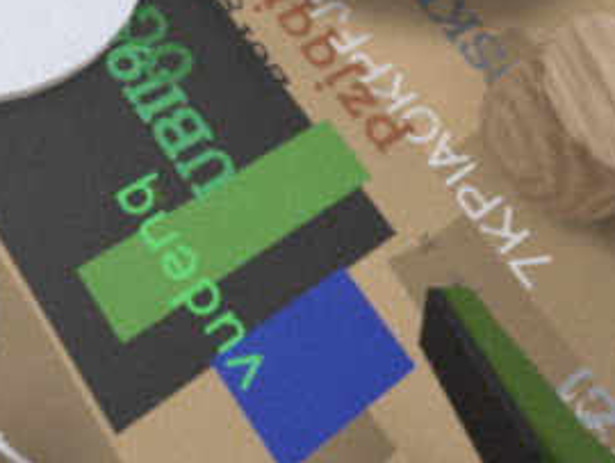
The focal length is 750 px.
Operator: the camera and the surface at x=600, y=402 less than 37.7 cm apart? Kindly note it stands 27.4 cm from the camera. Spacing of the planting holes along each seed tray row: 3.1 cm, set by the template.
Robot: Yes
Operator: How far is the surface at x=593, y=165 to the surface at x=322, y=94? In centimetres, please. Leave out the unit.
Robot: 8.8
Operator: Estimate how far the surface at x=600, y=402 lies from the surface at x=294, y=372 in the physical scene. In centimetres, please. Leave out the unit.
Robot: 10.2
